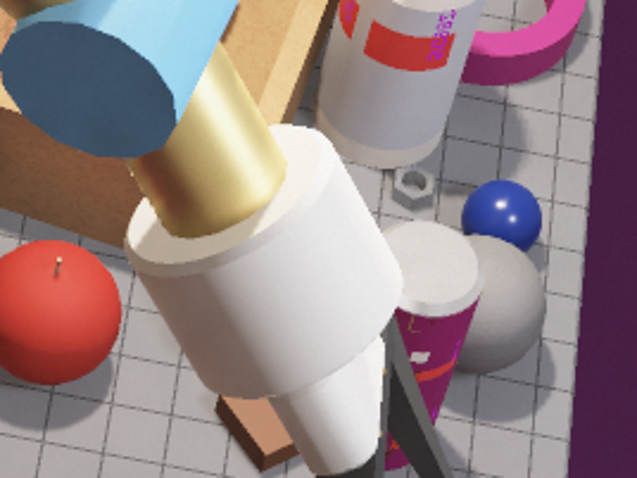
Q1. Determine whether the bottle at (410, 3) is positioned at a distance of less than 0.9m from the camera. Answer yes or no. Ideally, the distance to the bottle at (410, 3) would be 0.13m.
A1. No

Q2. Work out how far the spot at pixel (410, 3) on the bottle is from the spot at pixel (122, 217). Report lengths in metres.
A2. Roughly 0.17m in a straight line.

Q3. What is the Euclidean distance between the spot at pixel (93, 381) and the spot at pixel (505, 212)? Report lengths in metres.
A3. Looks like 0.22m.

